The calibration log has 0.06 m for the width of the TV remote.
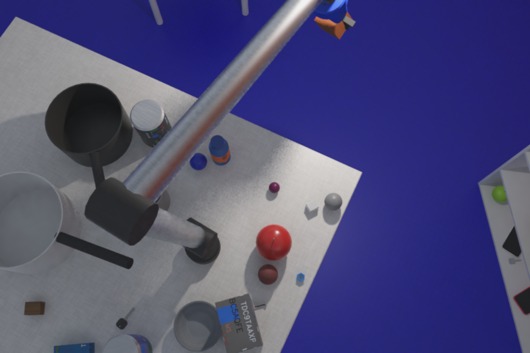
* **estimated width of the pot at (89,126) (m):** 0.19
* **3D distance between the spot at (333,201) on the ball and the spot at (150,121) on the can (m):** 0.43
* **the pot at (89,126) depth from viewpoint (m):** 1.2
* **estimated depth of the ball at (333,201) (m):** 1.11
